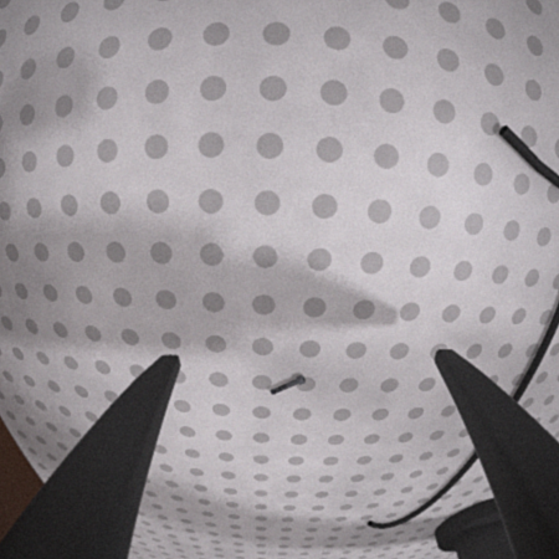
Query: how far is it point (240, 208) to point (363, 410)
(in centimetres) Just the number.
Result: 12.4
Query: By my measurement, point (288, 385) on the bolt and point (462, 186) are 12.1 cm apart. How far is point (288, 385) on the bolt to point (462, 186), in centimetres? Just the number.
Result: 12.1
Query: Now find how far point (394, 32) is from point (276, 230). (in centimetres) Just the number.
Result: 9.2
